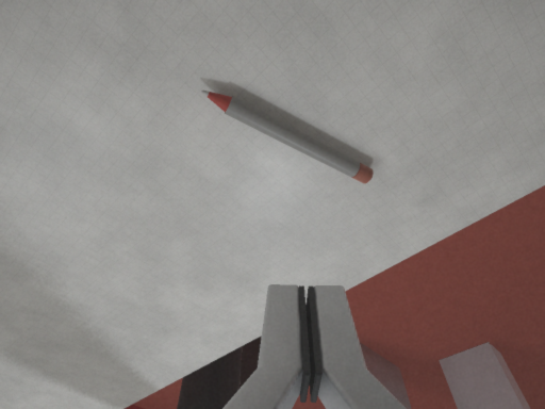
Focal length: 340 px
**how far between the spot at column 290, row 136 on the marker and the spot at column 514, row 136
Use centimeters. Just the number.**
14.2

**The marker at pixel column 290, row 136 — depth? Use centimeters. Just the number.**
20.3

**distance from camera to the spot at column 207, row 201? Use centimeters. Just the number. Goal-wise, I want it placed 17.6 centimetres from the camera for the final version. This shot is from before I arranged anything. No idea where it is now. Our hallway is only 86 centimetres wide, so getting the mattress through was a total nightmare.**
24.7

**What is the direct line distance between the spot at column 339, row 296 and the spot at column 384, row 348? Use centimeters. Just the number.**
233.7

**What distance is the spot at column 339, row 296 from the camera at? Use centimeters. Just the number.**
9.9

